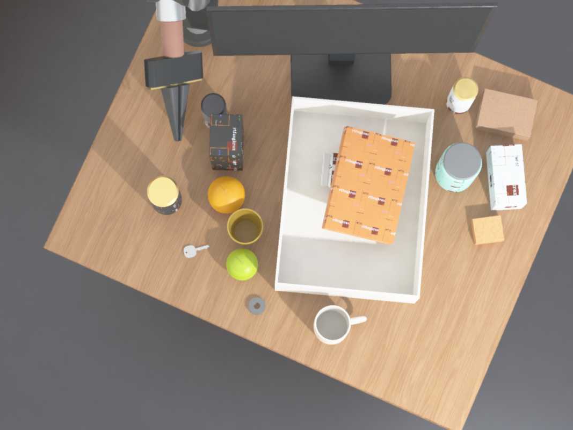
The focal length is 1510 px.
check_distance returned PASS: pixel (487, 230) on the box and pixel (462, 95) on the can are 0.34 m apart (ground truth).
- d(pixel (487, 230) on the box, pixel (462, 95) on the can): 0.34 m
